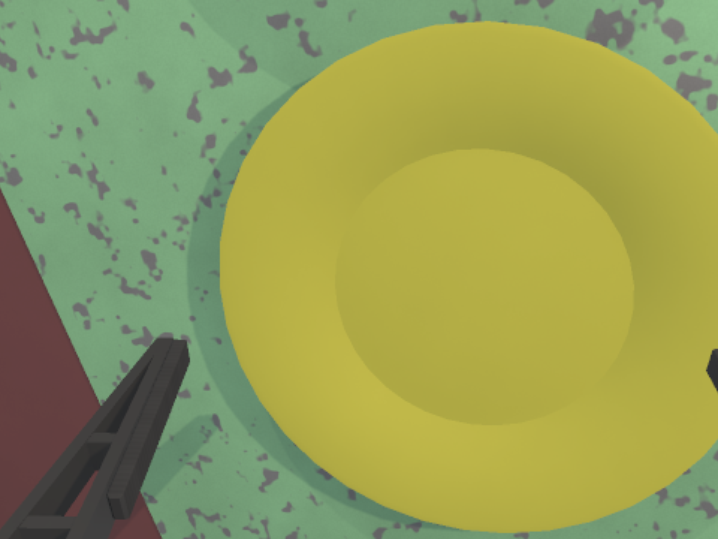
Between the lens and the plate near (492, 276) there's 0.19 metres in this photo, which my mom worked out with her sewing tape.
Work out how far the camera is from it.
0.19 metres
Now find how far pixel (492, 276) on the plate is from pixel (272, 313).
approx. 0.061 metres
